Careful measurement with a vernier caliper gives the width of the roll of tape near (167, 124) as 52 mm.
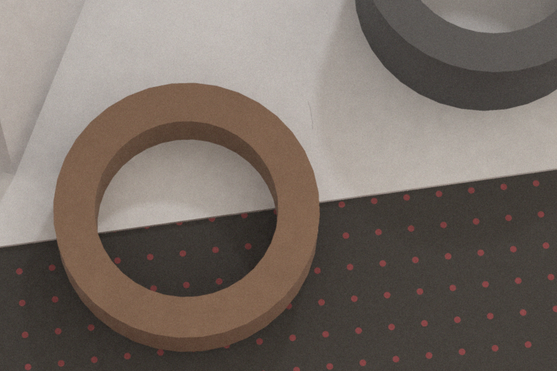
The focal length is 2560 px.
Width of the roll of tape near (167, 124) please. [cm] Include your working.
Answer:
Physical span ≈ 5.2 cm (given)
So the width is 5.2 cm.
